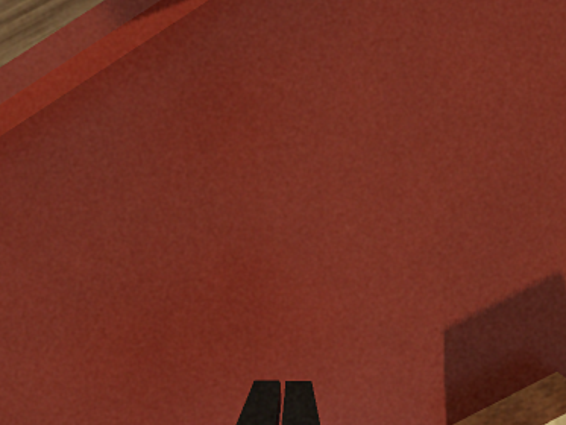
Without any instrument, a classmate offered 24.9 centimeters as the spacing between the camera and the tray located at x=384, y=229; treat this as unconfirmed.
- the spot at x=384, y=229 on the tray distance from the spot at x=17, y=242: 9.2 centimeters
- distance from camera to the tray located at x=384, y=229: 18.5 centimeters
